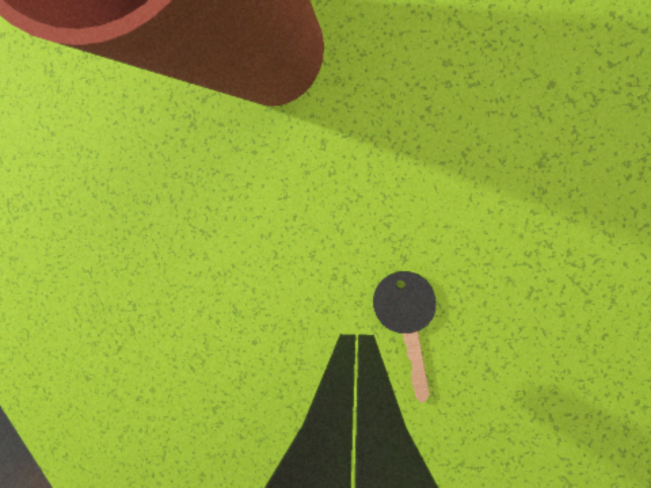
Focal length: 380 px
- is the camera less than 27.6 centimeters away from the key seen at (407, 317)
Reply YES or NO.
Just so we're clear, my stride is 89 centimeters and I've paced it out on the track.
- YES
